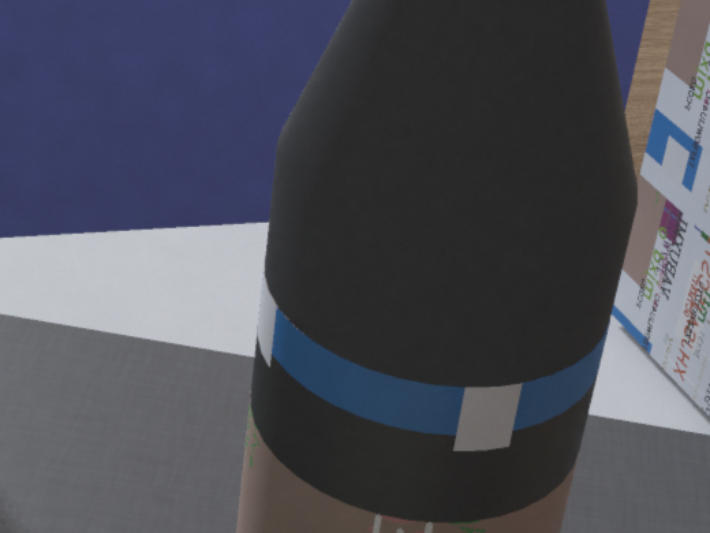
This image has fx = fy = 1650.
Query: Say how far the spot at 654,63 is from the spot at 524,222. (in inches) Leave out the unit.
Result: 91.3
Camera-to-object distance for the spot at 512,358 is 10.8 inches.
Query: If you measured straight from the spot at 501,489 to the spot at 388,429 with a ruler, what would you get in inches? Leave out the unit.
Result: 1
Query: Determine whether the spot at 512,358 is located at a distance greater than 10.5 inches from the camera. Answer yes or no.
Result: Yes.
